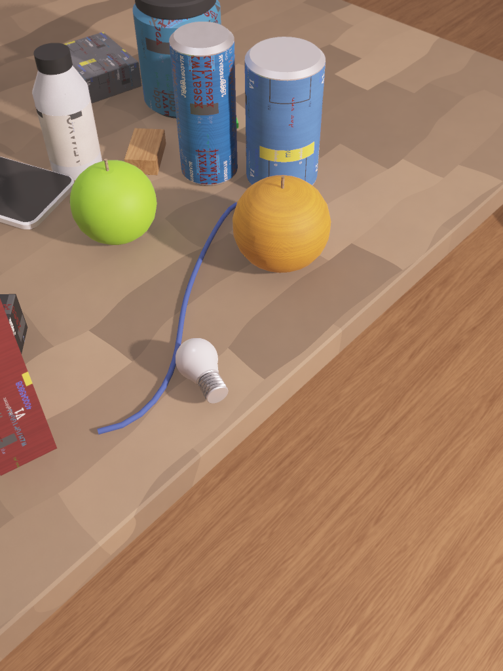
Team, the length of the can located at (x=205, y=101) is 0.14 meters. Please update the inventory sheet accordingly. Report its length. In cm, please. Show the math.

True size = 14.0 cm (from the question)
So the length is 14.0 cm.
